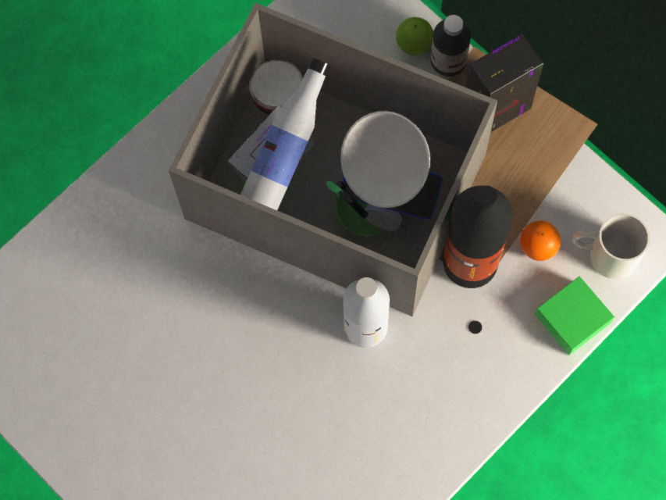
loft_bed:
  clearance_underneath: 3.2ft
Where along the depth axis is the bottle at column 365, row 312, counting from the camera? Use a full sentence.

The z-distance from the camera to the bottle at column 365, row 312 is 7.2ft.

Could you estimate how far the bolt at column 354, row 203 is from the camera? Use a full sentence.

The range from the camera to the bolt at column 354, row 203 is 7.5ft.

